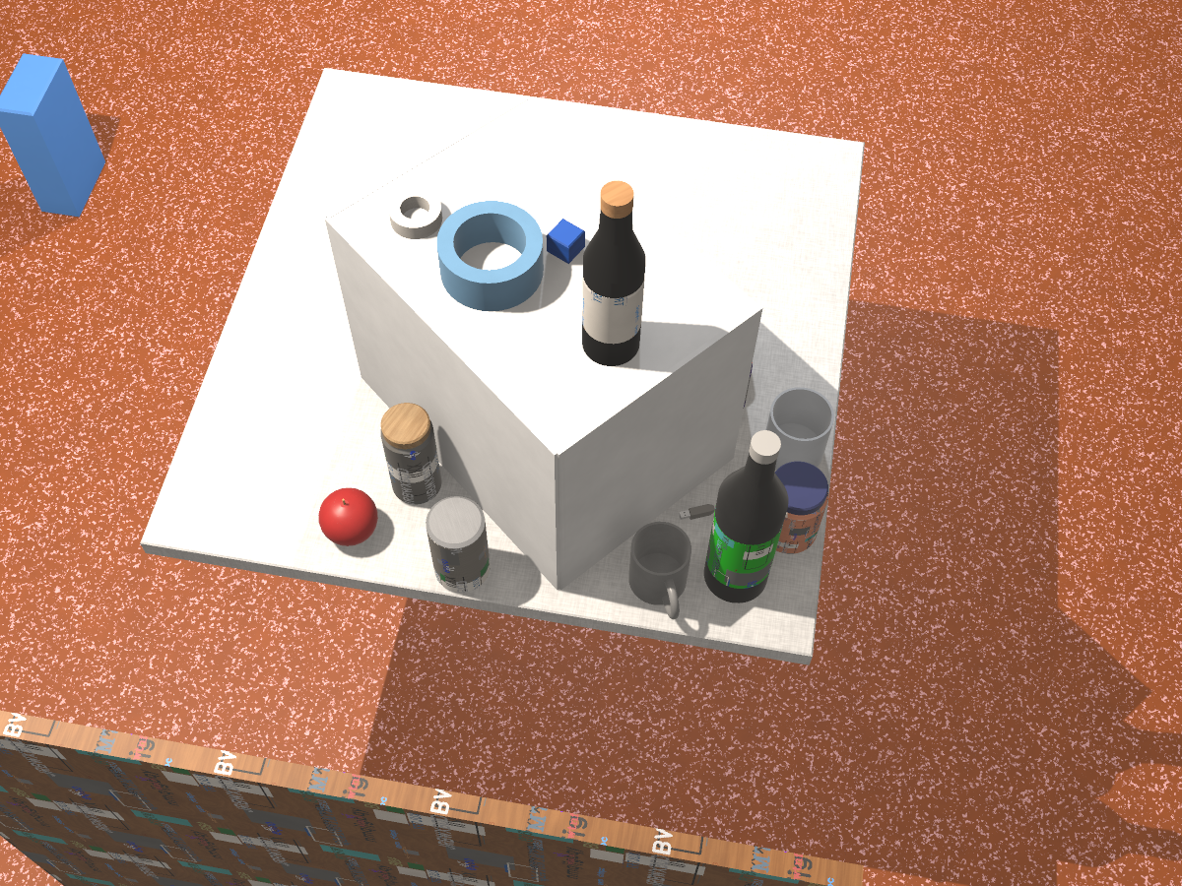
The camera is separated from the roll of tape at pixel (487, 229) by 1.5 meters.
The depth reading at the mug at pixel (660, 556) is 1.66 meters.
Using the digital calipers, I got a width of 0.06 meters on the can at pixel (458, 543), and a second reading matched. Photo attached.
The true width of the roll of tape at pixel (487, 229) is 0.1 meters.
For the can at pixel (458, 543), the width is 0.06 meters.
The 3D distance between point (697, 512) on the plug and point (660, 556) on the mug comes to 0.07 meters.
